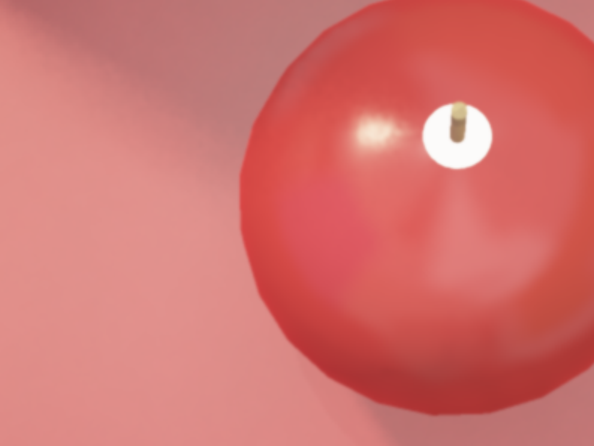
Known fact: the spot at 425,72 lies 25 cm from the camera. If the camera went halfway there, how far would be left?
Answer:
12.5 cm.
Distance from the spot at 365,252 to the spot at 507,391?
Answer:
2.5 cm.
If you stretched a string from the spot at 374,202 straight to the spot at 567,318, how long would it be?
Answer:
2.6 cm.
